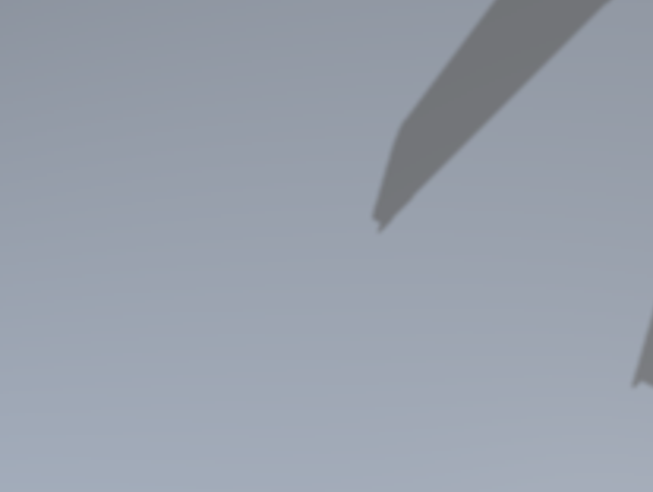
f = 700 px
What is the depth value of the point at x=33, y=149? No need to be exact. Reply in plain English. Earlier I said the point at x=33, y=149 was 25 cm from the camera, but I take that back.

21 cm or so.

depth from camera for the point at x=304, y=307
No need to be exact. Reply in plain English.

The camera is 18 cm from the point at x=304, y=307.

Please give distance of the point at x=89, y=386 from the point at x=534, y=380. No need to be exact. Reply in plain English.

About 11 cm.

